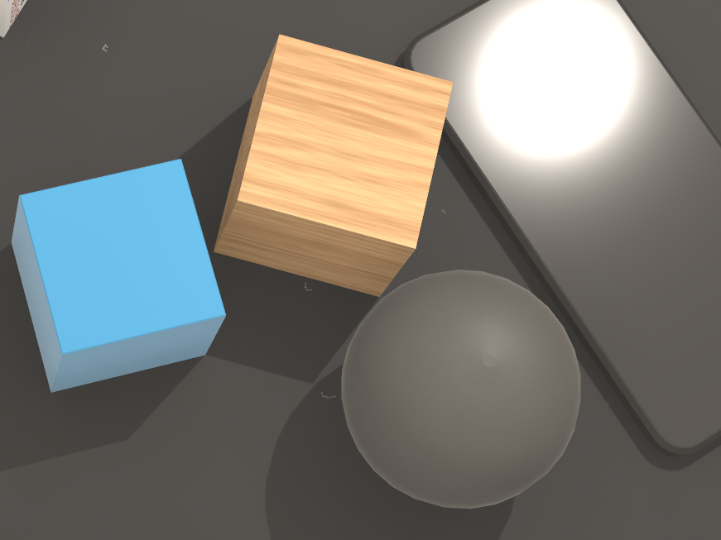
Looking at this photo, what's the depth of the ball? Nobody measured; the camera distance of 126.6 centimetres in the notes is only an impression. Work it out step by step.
Real span ≈ 6.5 cm
Edges: (341, 389), (580, 389)
Span in the image = 580 − 341 = 239 px
Focal length ≈ 2350 px
Depth = focal length × real span / span in the image = 2350 × 6.5 / 239 = 63.9 cm
